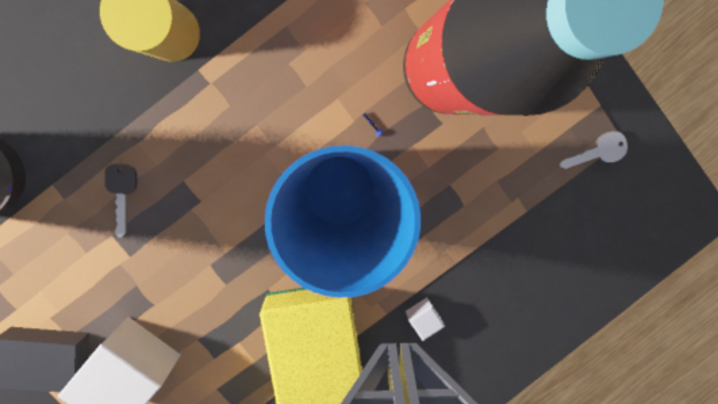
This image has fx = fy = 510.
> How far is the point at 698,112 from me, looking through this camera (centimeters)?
102 centimetres
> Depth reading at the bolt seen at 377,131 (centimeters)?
36 centimetres
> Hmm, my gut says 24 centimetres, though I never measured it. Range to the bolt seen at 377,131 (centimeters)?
36 centimetres
